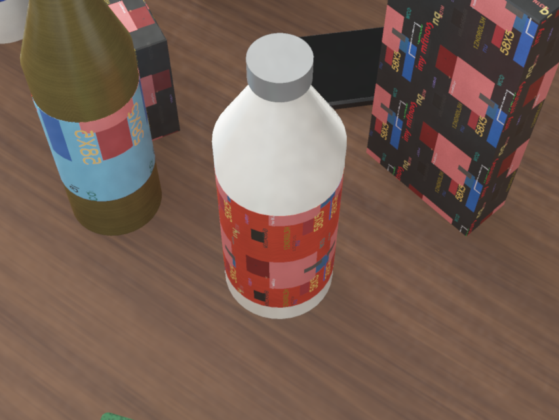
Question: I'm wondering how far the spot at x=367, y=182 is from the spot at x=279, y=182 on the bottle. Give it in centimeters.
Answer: 18

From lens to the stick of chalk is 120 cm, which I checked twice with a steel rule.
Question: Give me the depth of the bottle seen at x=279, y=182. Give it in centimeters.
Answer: 41.5

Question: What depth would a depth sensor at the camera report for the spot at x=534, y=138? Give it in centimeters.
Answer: 60.6

